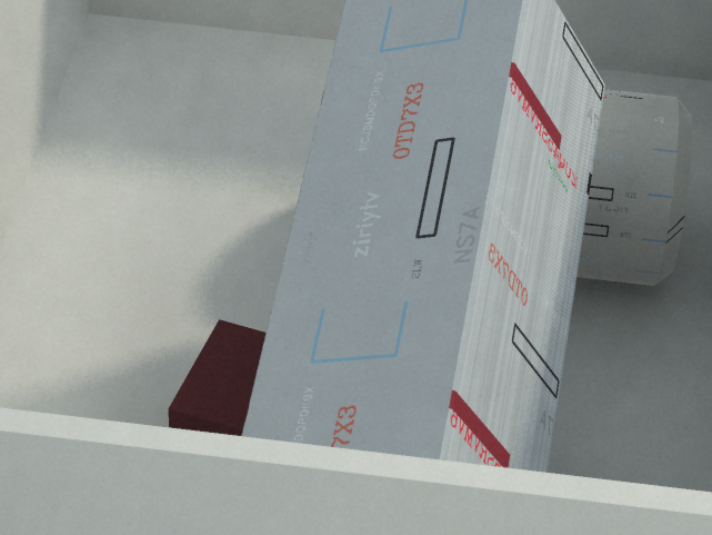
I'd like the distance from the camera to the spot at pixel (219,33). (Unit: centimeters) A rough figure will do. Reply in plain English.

Somewhere near 90cm.

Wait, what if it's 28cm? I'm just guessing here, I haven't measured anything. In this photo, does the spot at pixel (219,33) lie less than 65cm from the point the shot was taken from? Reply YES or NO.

NO

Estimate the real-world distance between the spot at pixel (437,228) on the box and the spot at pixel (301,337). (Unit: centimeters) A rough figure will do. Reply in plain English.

Straight line: 5cm.

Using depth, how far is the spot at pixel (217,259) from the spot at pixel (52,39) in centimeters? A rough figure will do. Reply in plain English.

Roughly 13cm.

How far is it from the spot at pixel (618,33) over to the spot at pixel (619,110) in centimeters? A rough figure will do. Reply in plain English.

About 13cm.

